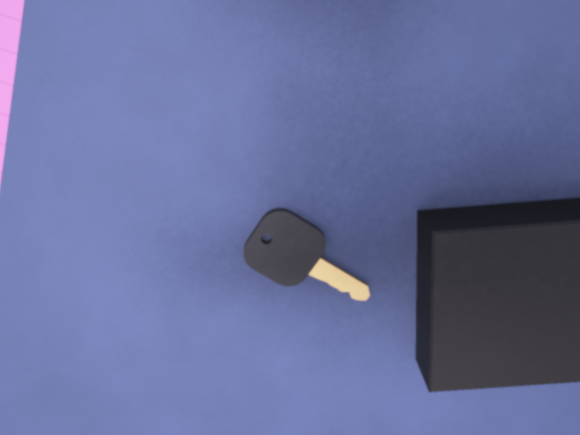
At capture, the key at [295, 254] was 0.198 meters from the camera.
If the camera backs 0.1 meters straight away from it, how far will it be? 0.298 meters.
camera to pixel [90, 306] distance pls 0.208 meters.
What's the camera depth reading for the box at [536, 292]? 0.185 meters.
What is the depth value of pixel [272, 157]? 0.188 meters.
